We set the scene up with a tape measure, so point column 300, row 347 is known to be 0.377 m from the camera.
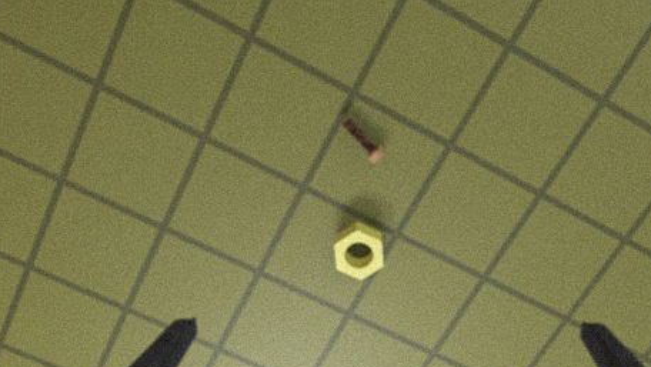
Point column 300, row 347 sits 0.377 m from the camera.
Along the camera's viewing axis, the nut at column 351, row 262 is 0.345 m out.
